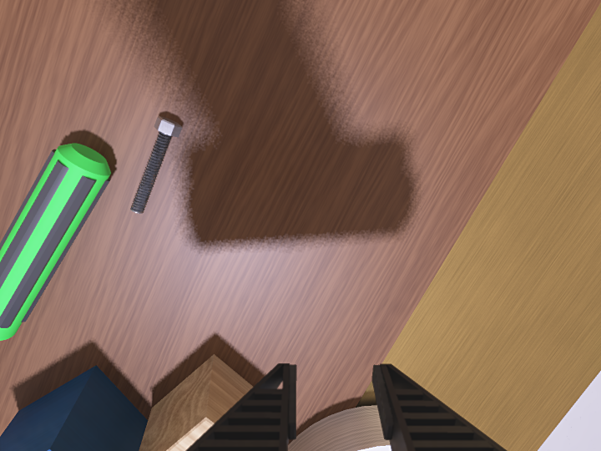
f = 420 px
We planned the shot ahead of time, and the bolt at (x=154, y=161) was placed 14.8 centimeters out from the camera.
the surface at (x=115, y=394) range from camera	17.7 centimeters
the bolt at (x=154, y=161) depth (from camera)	14.8 centimeters
